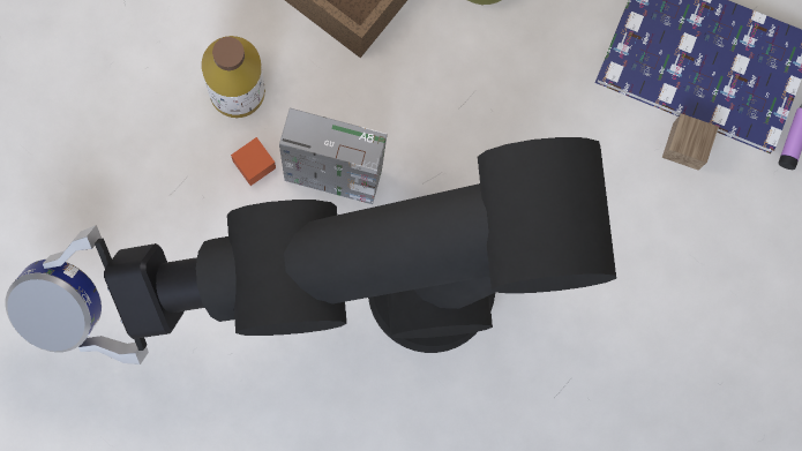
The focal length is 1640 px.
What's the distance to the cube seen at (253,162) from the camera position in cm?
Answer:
roughly 165 cm
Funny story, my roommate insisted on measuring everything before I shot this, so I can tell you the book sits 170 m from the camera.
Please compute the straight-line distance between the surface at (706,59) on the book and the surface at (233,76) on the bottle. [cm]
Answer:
roughly 50 cm
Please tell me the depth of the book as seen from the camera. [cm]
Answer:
I think there's been a mix-up: it looks like 170 cm, not 170 m.
